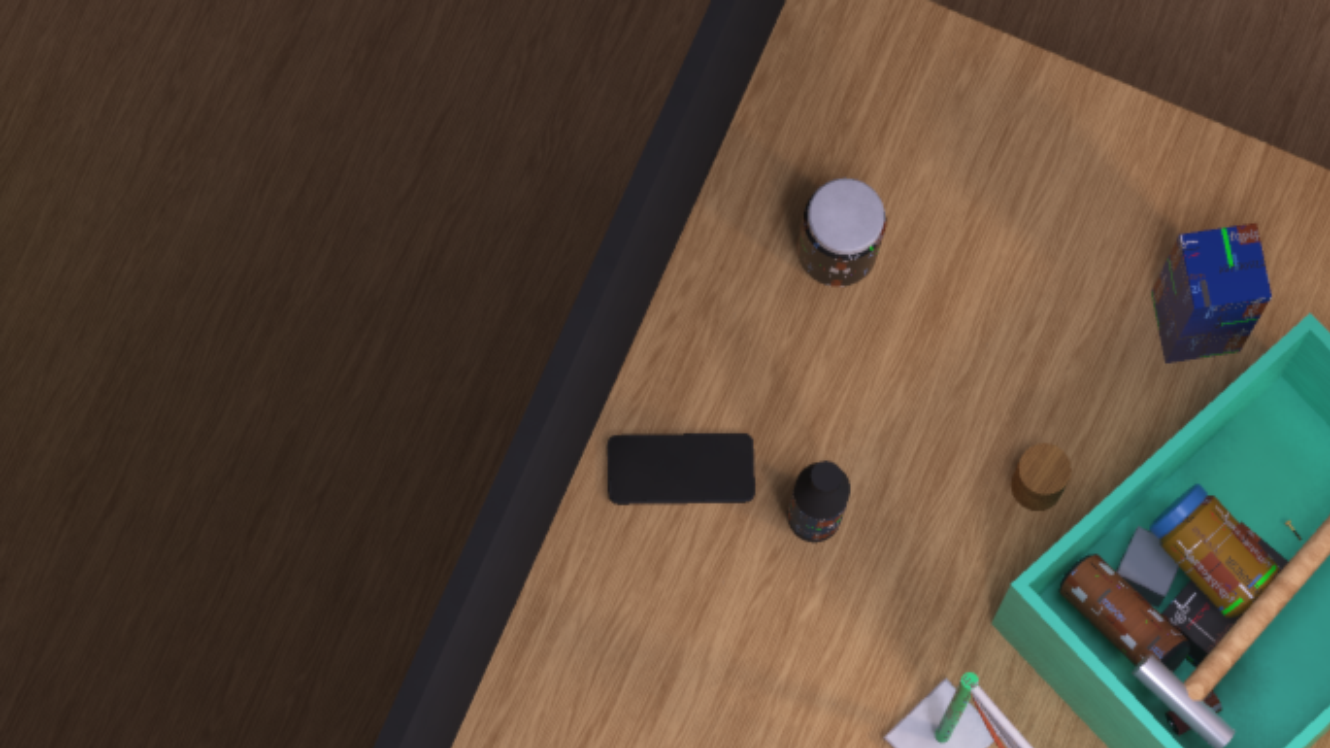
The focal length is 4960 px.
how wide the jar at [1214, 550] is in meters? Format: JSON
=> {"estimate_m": 0.07}
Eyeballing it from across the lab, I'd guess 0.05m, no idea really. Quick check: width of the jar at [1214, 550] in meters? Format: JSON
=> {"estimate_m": 0.07}
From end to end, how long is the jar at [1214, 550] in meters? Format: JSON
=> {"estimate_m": 0.12}
